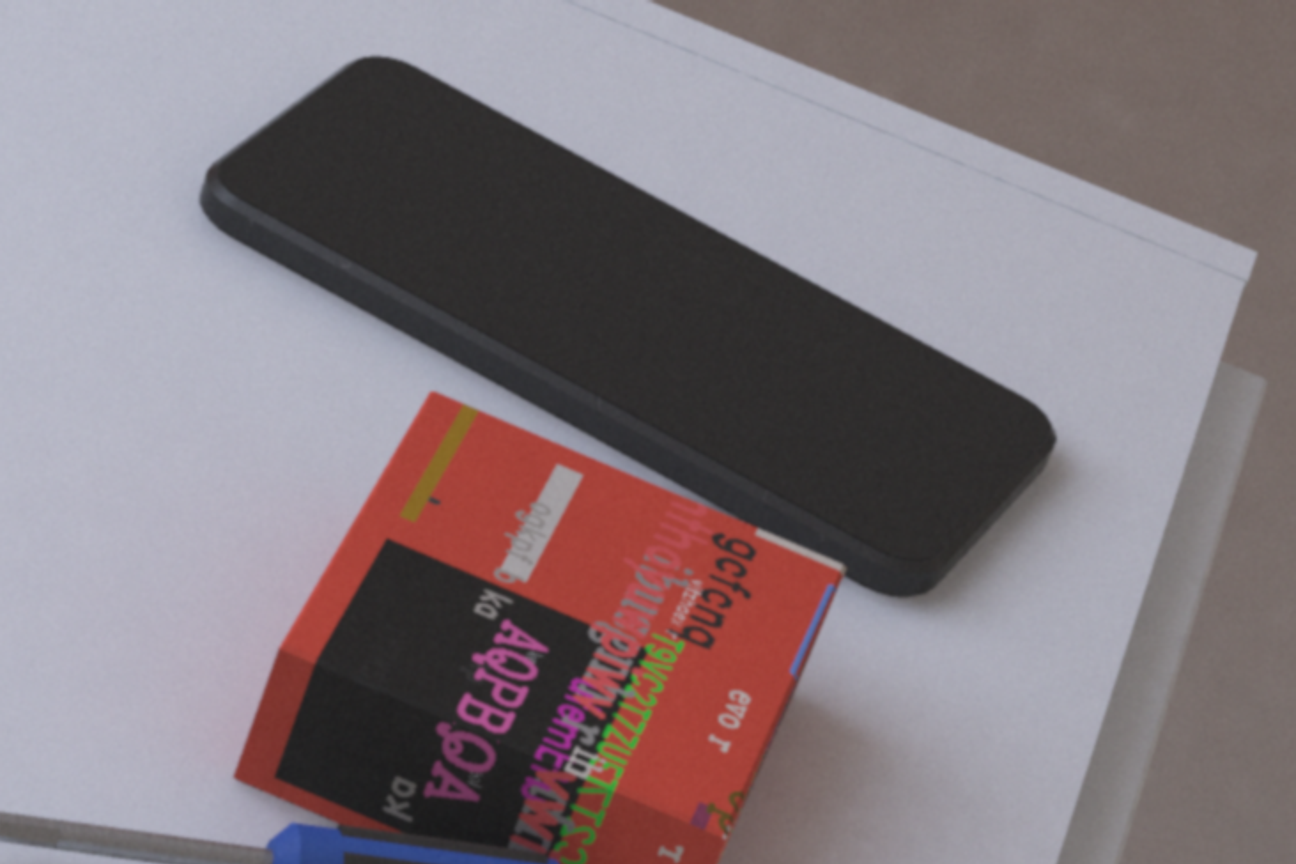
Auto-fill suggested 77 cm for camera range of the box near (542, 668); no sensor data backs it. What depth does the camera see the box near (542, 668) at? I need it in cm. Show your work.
True span ≈ 7.7 cm
Endpoints: (321, 579), (759, 766)
Span in pixels = √((759 - 321)² + (766 - 579)²) = 476 px
Focal length ≈ 6190 px
Distance from the camera = focal length × true span / span in pixels = 6190 × 7.7 / 476 = 100.1 cm
